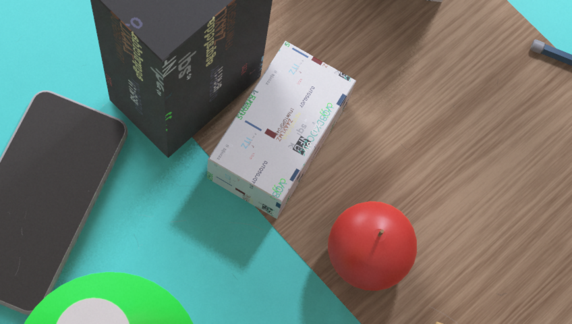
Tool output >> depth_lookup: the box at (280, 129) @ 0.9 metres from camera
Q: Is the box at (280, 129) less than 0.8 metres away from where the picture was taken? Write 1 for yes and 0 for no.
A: 0
